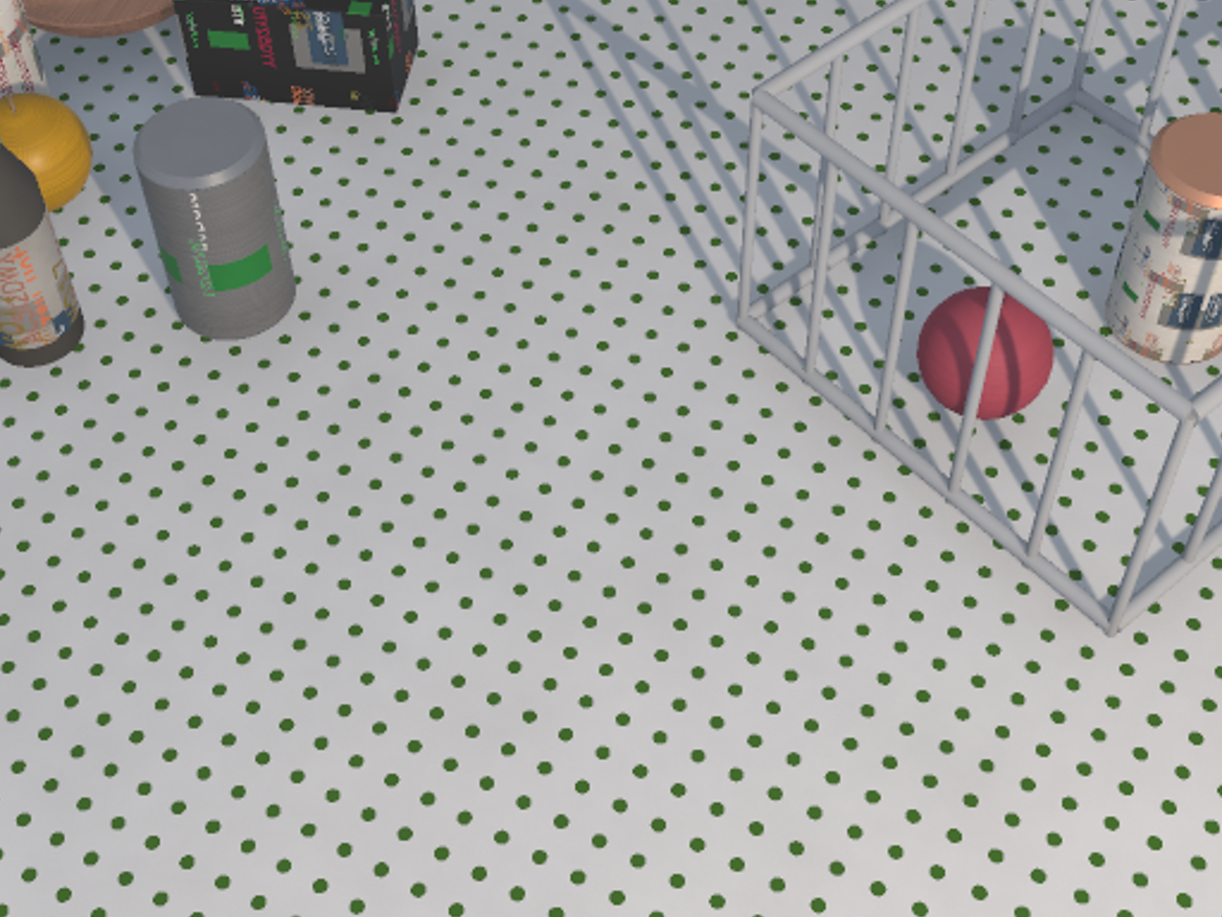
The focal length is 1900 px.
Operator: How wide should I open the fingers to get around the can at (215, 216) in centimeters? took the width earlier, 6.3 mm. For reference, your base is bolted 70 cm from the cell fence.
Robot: About 6.3 cm, going by the photo. Is 6.3 mm a typo?
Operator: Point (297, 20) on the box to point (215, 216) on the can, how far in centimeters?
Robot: 18.8 cm.
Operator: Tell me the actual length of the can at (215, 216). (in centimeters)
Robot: 13.1 cm.
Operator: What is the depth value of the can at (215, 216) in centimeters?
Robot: 94.2 cm.
